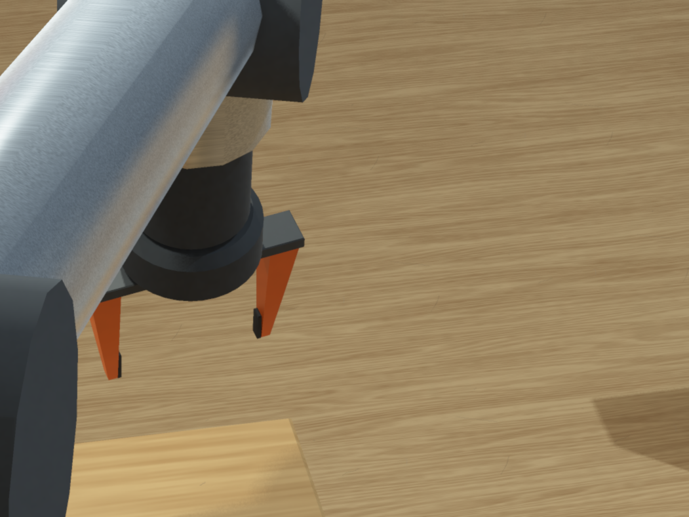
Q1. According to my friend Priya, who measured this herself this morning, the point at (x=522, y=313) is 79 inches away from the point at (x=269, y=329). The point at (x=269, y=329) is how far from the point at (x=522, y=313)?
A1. 79 inches

